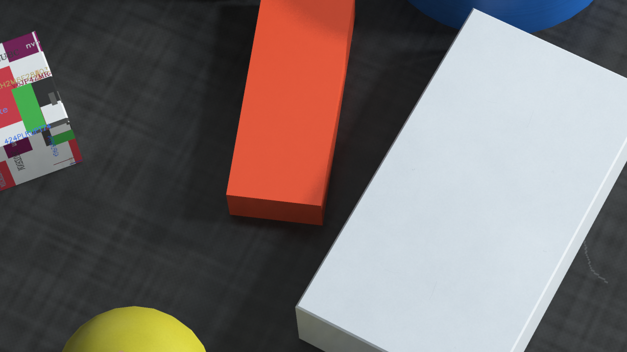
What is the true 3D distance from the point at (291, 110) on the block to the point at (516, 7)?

10.6 cm

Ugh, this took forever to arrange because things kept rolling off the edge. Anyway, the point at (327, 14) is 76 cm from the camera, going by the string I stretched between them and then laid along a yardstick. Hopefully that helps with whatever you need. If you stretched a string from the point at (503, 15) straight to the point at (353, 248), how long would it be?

12.1 cm

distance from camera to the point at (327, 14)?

76 cm

